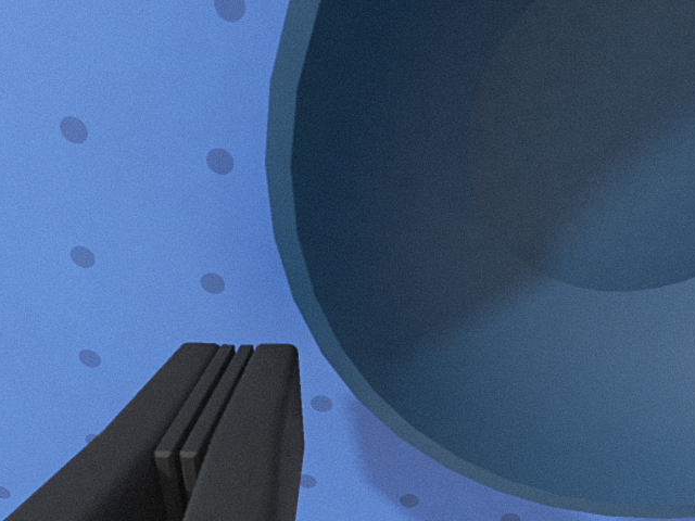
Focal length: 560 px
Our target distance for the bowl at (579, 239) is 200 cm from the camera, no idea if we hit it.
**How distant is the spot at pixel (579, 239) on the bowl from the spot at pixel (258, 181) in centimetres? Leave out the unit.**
5.8

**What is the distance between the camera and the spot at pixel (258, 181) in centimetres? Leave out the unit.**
10.2

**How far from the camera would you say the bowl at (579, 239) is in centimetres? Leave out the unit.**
9.5

